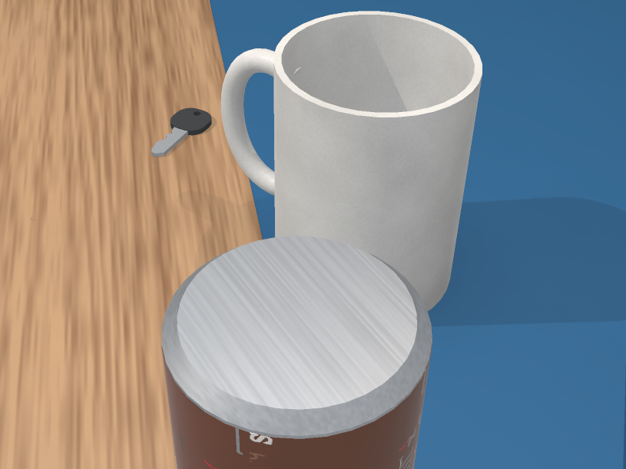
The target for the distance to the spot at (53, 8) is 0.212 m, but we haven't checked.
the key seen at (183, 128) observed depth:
0.493 m
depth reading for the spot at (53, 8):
0.6 m
